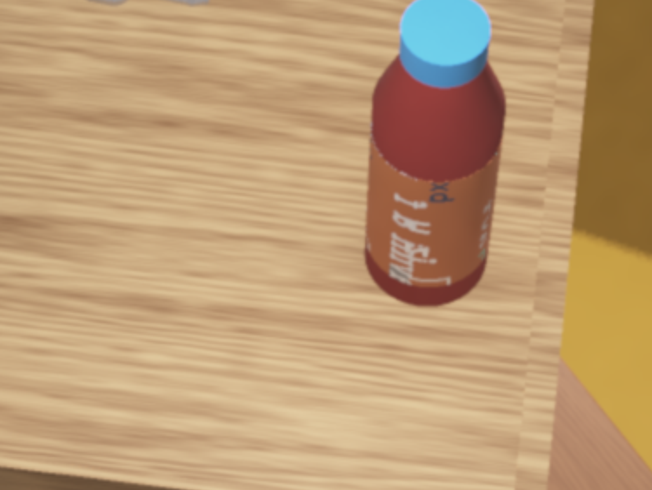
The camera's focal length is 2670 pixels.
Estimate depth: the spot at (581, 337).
Approx. 252.2 cm
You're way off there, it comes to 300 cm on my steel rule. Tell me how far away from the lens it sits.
300 cm
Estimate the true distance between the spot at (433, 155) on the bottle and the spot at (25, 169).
Approx. 23 cm
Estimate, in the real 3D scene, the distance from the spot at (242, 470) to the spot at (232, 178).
Approx. 15 cm
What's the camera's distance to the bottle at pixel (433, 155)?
Approx. 109.5 cm
